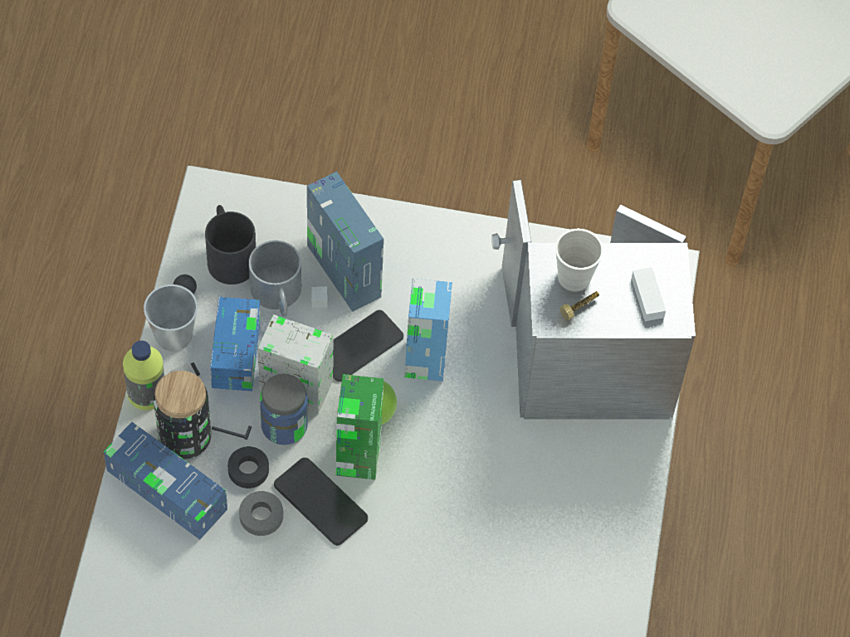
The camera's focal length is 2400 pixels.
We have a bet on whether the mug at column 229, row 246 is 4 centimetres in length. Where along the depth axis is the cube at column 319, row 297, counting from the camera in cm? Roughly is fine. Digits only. 398
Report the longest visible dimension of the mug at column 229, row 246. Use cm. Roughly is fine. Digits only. 12
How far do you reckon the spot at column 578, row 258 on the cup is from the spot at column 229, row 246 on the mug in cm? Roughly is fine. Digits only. 65
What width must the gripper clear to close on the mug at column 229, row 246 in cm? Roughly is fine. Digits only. 8
